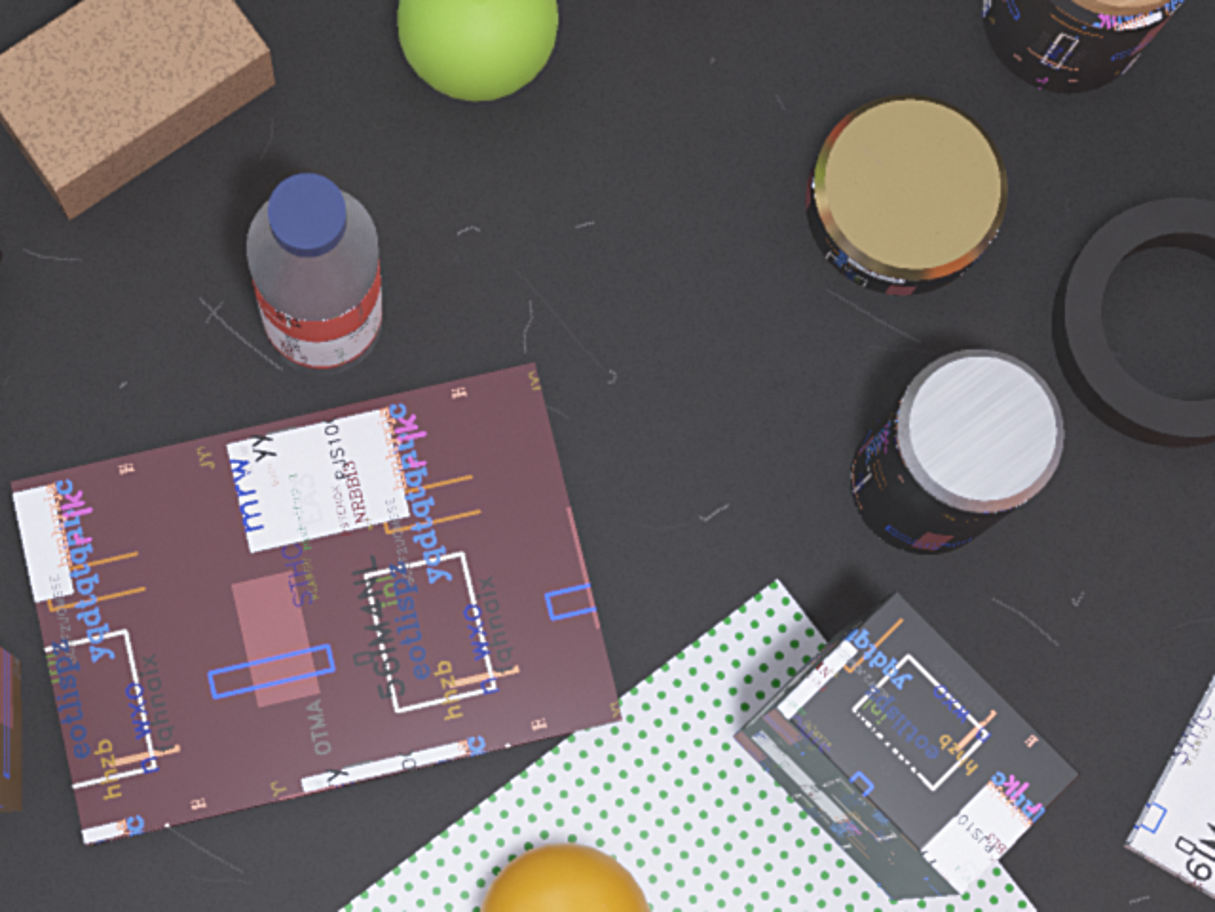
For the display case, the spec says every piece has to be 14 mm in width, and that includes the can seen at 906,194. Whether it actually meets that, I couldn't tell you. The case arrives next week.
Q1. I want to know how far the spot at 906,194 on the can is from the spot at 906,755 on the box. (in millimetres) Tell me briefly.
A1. Around 276 mm, point to point.

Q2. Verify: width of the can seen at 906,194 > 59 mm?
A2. Yes.

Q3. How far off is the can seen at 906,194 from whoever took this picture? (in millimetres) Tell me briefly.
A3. Estimated at 1116 mm.

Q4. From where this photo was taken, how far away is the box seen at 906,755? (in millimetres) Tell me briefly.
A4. I'd estimate 961 mm.

